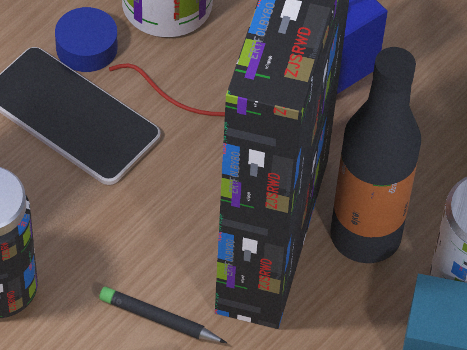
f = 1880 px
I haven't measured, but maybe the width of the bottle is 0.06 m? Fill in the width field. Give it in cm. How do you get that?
Depth: about 146.0 cm
Edge pixels: (341, 147), (417, 162)
Size in pixels = sqrt((417 - 341)^2 + (162 - 147)^2) = 77 px
Real size = depth * size in pixels / focal length = 146.0 * 77 / 1880 = 6.0 cm
